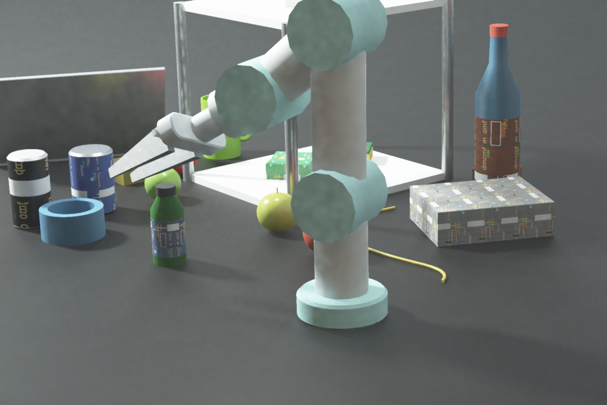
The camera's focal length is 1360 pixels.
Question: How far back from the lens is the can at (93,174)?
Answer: about 2.27 metres

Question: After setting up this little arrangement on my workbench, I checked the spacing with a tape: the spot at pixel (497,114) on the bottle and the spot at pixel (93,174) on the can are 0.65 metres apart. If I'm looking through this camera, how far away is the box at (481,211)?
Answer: about 2 metres

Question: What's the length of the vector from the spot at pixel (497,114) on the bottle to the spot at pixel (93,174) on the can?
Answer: 0.65 metres

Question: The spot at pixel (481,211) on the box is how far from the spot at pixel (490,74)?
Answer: about 0.26 metres

